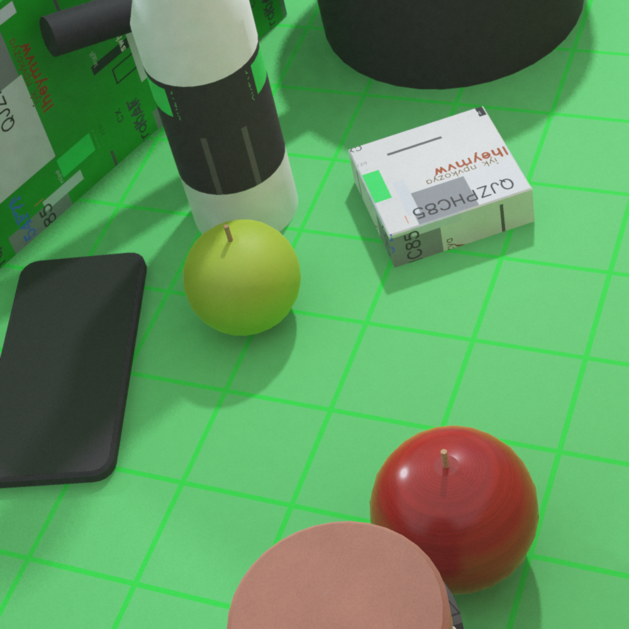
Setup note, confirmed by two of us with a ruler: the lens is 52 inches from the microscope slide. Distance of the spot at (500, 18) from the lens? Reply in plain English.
Looks like 31.3 inches.
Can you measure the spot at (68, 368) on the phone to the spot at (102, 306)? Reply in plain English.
About 1.7 inches.
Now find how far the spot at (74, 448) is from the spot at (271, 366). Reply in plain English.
About 4.2 inches.
